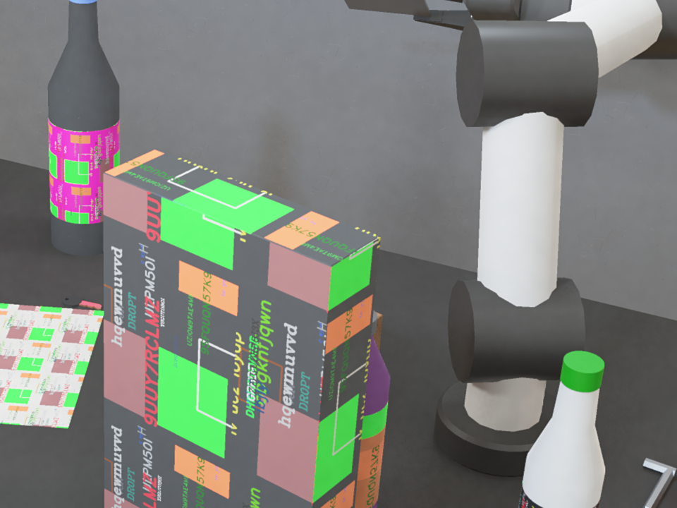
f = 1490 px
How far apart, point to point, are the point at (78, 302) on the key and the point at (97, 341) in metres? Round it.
Roughly 0.07 m.

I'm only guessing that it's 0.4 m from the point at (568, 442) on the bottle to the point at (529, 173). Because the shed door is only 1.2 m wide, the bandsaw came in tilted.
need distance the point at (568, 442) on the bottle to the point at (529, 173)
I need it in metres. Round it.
roughly 0.27 m

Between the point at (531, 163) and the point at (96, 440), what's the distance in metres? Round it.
approx 0.46 m

